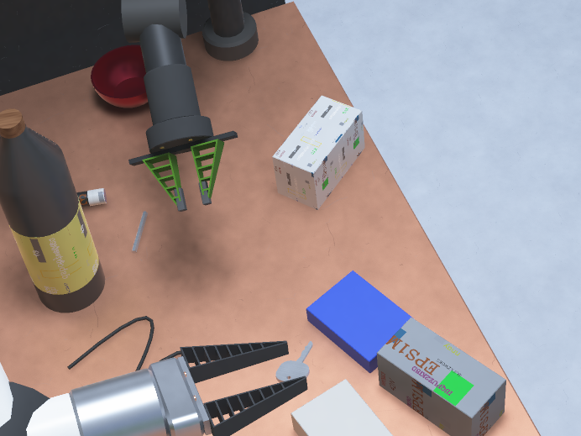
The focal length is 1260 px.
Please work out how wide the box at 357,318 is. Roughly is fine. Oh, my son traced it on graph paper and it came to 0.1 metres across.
0.1 metres
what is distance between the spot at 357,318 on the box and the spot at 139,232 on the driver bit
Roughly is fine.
about 0.33 metres
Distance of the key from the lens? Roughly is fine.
about 1.19 metres
